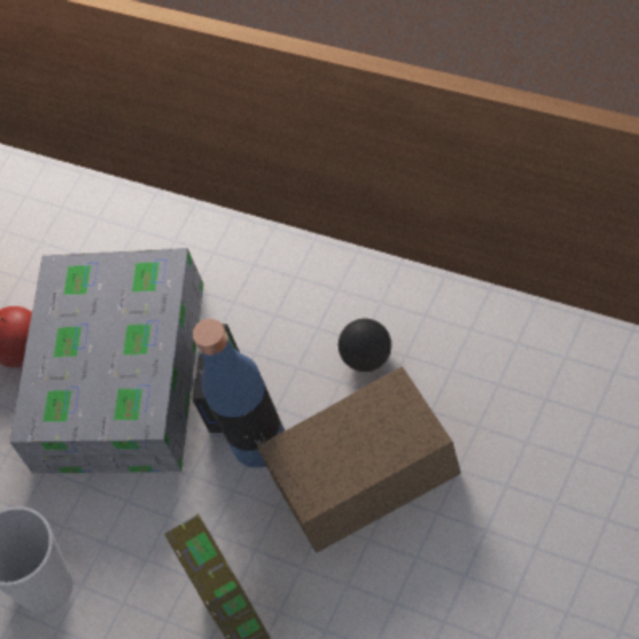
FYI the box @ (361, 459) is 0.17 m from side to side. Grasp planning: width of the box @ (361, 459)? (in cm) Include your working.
Real size ≈ 17.0 cm, as given
There's nothing to calculate: the width is 17.0 cm.
